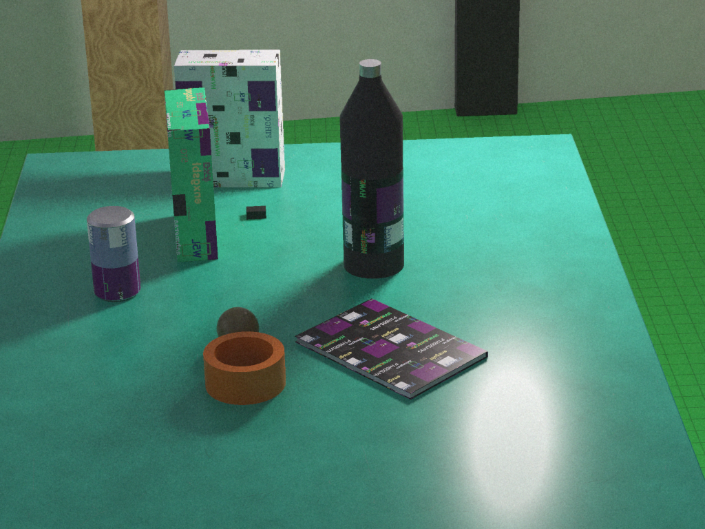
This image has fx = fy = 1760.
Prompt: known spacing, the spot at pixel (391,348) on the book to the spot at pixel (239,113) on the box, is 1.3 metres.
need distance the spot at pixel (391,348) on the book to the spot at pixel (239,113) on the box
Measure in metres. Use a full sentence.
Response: The straight-line distance between the spot at pixel (391,348) on the book and the spot at pixel (239,113) on the box is 1.3 metres.

